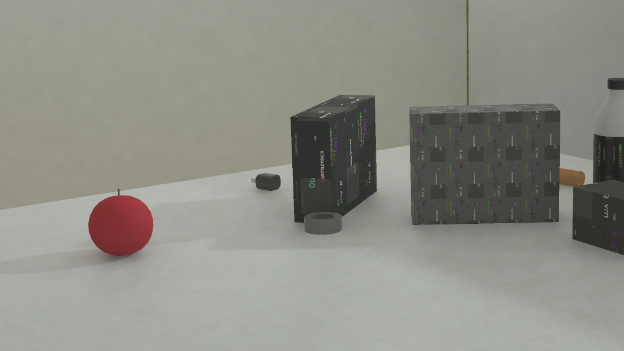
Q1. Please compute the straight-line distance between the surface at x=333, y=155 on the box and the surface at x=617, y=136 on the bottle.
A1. Approximately 0.4 m.

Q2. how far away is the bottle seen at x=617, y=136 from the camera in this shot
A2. Approximately 1.61 m.

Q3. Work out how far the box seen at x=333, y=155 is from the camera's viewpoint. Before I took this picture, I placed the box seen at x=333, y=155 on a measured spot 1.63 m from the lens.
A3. 1.63 m.

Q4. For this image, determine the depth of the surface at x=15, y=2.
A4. Approximately 3.84 m.

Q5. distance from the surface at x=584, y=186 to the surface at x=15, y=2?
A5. Approximately 2.75 m.

